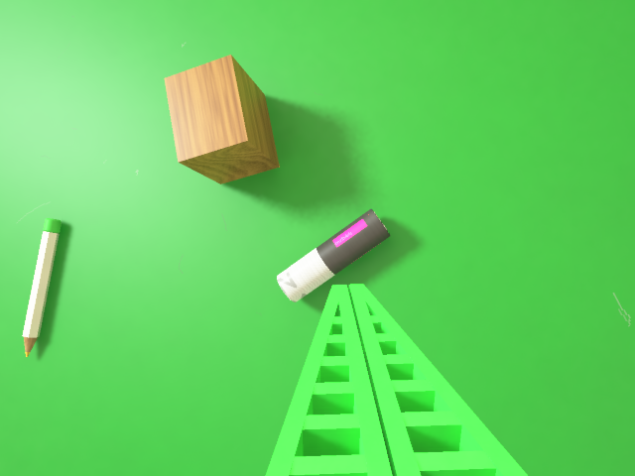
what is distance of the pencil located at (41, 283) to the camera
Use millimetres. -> 298 mm
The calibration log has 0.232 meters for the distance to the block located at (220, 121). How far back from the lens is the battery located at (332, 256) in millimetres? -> 241 mm
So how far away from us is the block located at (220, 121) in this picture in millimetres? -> 232 mm
